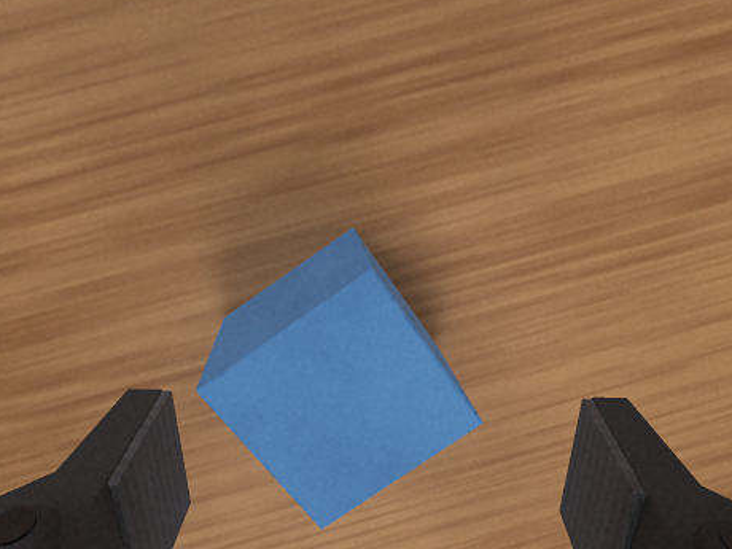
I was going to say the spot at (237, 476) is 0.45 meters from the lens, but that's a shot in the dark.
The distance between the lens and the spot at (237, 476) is 0.18 meters.
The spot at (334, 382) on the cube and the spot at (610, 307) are 0.1 meters apart.
